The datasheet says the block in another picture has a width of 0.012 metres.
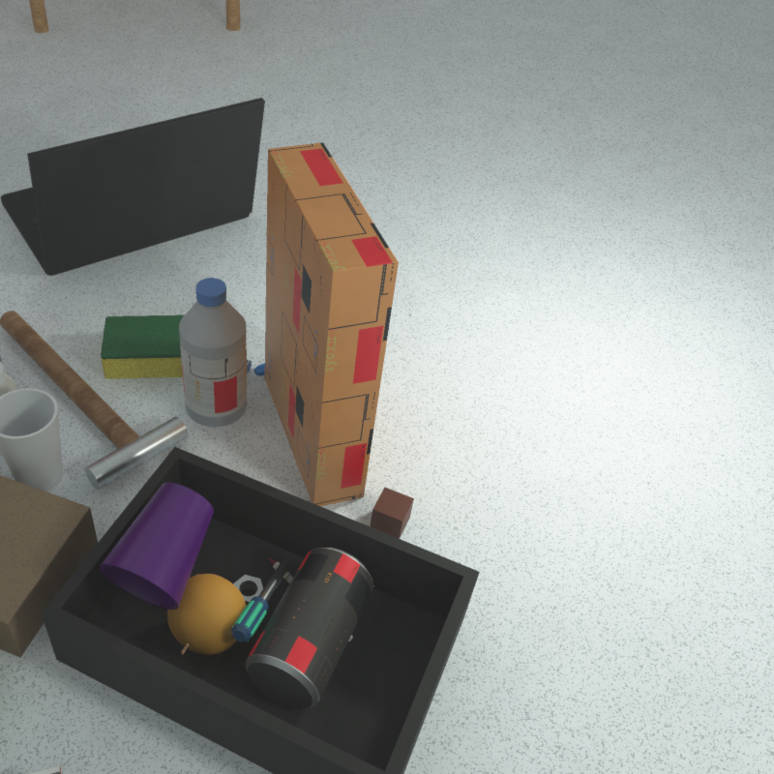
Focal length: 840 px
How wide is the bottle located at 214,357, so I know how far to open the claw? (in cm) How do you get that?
Depth ~ 85.9 cm
Opposite edges: (181, 352), (246, 352)
Span in pixels = 246 - 181 = 65 px
True span = depth * span in pixels / focal length = 85.9 * 65 / 840 = 6.6 cm
